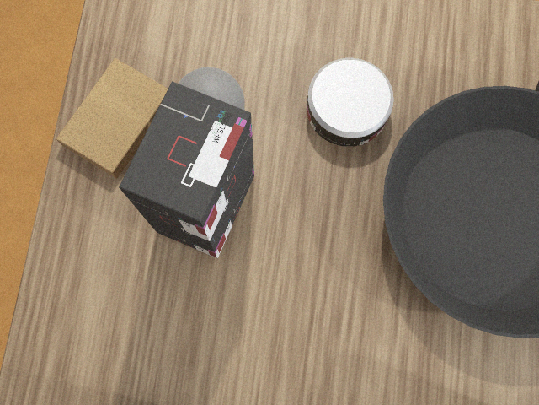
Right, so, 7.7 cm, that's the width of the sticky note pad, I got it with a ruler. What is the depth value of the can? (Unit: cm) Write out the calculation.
Physical size: about 8.4 cm
Opposite edges: (306, 102), (392, 102)
Apparent size = 392 - 306 = 86 px
Focal length: about 630 px
Depth = focal length * physical size / apparent size = 630 * 8.4 / 86 = 61.5 cm
